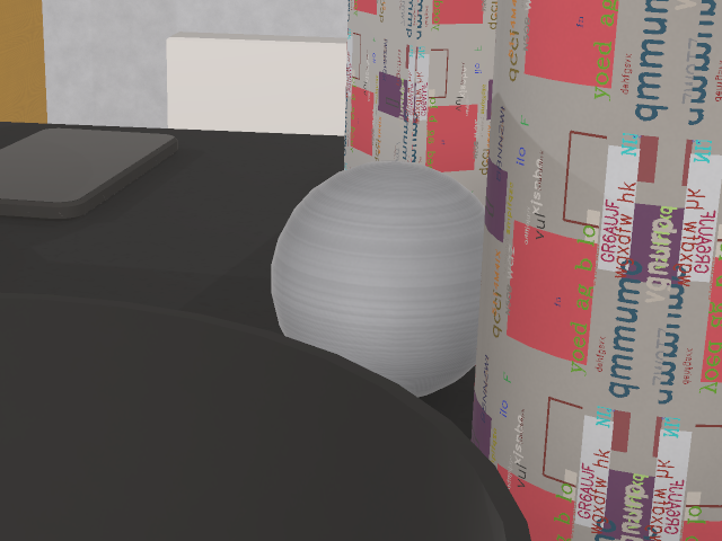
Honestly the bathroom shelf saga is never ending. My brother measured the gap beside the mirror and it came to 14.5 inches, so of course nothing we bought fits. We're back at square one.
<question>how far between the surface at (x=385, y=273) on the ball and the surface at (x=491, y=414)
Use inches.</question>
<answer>2.4 inches.</answer>
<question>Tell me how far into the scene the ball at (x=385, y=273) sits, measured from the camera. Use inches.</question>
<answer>12.4 inches.</answer>
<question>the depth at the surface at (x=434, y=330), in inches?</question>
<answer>12.5 inches.</answer>
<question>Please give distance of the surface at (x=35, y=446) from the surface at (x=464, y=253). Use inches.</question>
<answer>5.2 inches.</answer>
